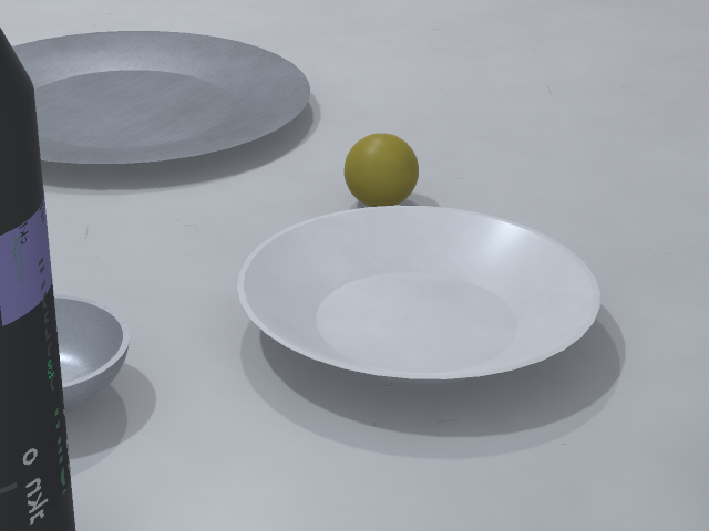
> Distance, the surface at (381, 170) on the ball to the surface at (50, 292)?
33.6 cm
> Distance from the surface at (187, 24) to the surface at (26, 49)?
15 cm
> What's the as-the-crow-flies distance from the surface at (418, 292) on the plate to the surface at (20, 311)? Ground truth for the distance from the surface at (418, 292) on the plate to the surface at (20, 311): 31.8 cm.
31.8 cm
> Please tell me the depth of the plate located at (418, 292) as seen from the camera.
75.2 cm
